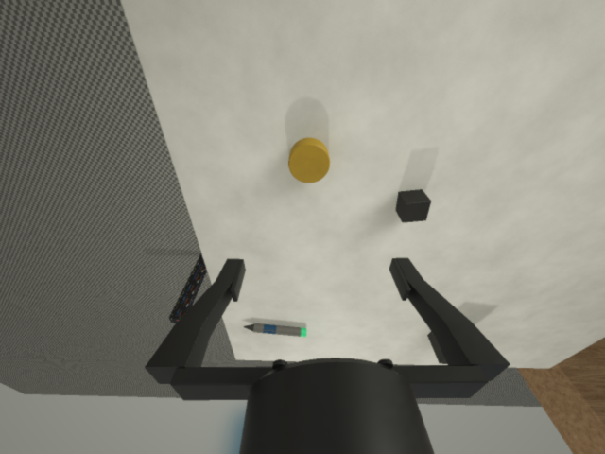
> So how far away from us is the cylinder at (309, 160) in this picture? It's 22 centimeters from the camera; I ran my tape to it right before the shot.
Using the given value, 22 centimeters.
